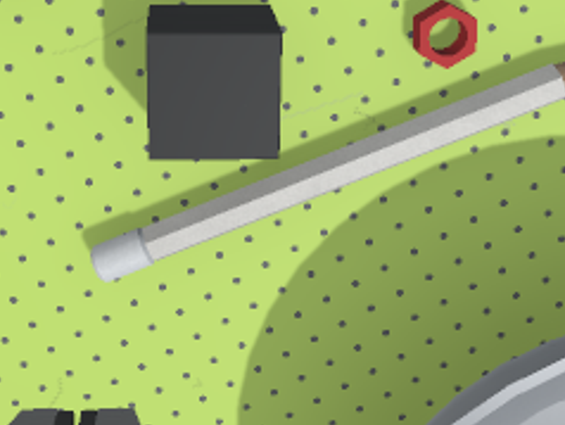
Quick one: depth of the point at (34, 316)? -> About 24.2 cm.
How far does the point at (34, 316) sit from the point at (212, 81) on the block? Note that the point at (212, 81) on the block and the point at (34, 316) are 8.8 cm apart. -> It comes to 8.8 cm.
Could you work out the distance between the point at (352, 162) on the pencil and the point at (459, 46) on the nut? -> Straight line: 3.7 cm.
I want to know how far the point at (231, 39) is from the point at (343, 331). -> It comes to 9.5 cm.
